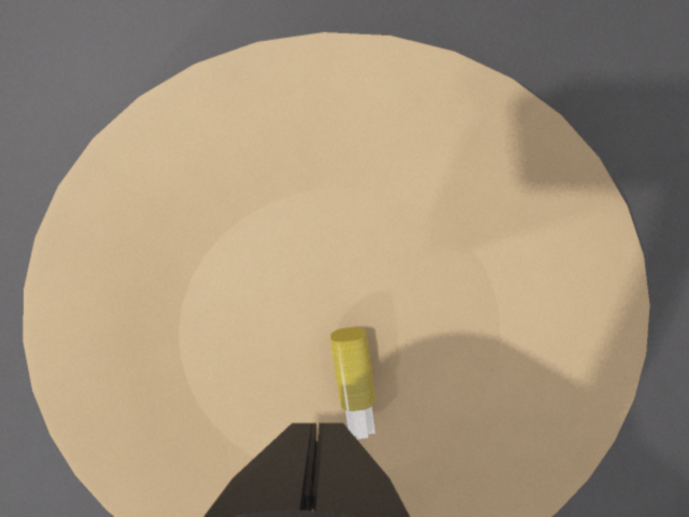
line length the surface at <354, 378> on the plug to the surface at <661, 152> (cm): 15.5
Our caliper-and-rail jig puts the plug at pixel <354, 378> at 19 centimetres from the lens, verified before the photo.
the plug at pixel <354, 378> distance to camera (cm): 19
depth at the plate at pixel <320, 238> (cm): 18.5
